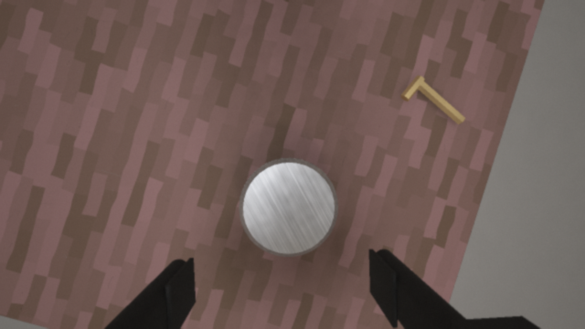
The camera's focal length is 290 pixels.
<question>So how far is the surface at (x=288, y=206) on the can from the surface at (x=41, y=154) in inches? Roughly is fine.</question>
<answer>9 in</answer>
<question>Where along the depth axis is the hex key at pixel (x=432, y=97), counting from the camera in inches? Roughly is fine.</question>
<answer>11 in</answer>
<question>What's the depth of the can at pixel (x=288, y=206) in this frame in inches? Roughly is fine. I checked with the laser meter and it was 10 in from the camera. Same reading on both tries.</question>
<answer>10 in</answer>
